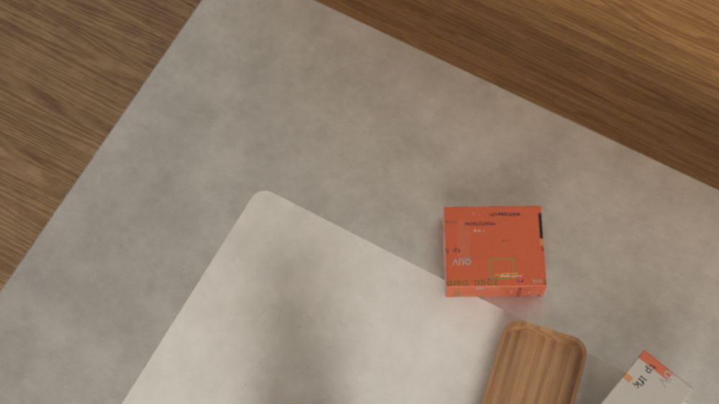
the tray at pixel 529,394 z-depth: 1.076m
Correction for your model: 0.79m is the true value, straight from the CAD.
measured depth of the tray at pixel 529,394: 0.79m
